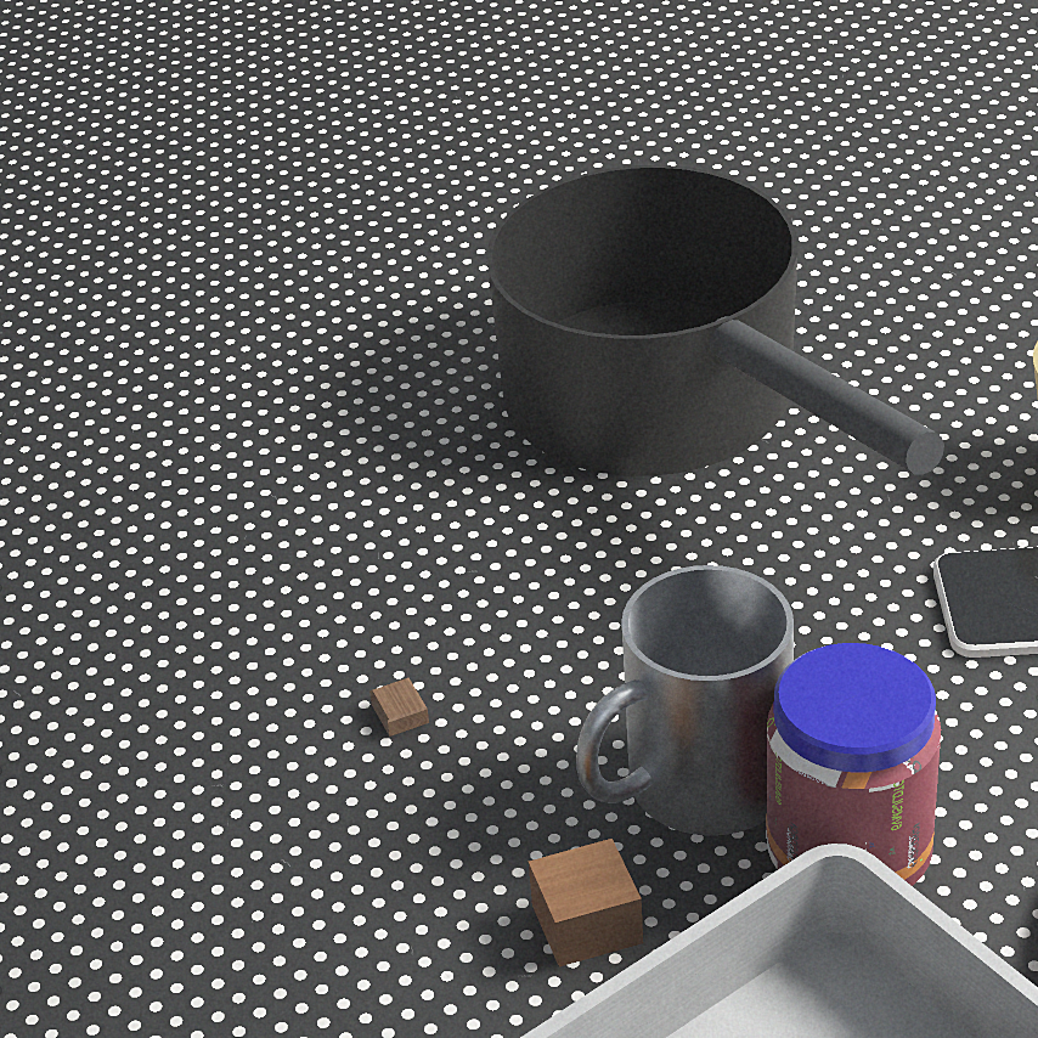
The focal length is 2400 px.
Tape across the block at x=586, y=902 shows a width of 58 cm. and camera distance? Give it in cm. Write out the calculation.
58 cm can't be right, so I'll go by the picture.
Physical size ≈ 4.4 cm
Opposite edges: (538, 915), (635, 888)
Size in pixels = √((635 - 538)² + (915 - 888)²) = 101 px
Depth = focal length × physical size / size in pixels = 2400 × 4.4 / 101 = 104.6 cm
